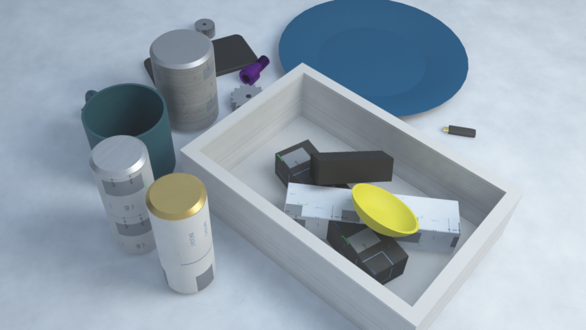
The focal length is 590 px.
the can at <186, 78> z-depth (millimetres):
679
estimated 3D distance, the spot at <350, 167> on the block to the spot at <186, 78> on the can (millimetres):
215
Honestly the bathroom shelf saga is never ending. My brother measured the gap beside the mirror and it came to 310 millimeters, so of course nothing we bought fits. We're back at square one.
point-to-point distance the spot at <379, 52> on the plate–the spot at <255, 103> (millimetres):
265
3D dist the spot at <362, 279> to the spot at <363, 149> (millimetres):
228
